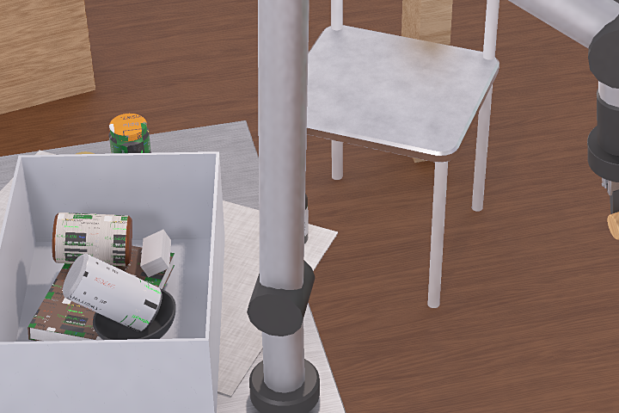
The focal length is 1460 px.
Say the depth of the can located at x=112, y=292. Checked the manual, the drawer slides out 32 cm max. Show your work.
True size ≈ 6.4 cm
Endpoints: (102, 314), (122, 271)
Apparent size = √((122 − 102)² + (314 − 271)²) = 47 px
Depth = focal length × true size / apparent size = 1460 × 6.4 / 47 = 198.8 cm
